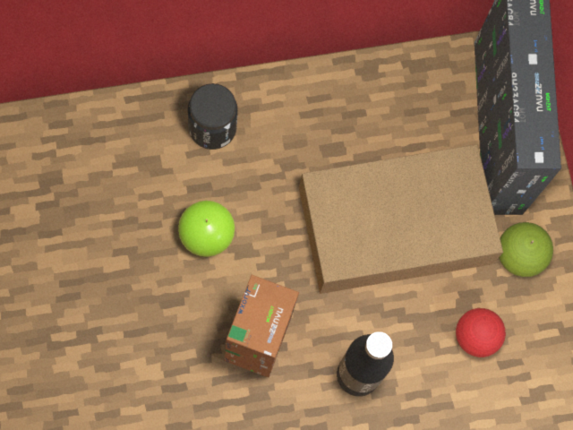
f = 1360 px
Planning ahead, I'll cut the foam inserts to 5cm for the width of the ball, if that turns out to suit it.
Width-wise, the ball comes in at 6cm.
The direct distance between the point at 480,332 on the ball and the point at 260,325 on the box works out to 31cm.
